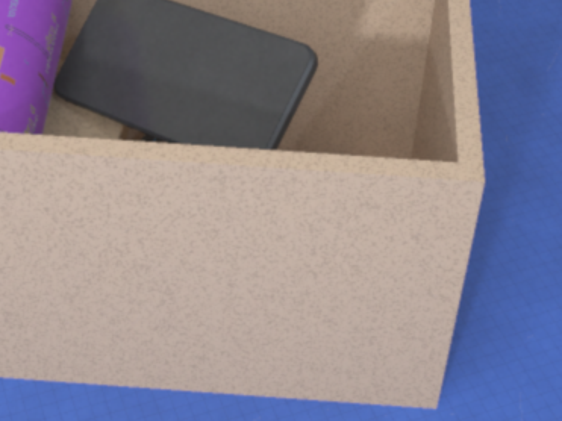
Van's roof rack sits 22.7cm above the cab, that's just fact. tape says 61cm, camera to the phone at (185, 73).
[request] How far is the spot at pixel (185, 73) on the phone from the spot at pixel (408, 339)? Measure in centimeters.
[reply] Straight line: 17.8cm.
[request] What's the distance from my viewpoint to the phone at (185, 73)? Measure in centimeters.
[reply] Depth: 61cm.
